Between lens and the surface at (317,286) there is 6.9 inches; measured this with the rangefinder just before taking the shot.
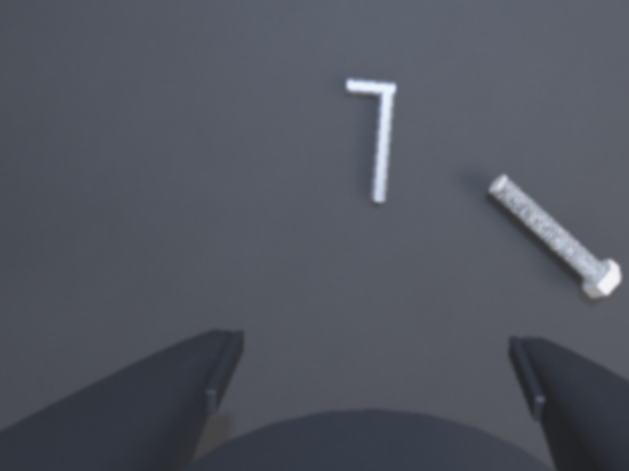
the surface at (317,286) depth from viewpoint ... 6.9 inches.
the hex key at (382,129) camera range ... 6.5 inches.
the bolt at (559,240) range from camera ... 6.4 inches.
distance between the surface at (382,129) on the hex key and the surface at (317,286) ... 1.8 inches.
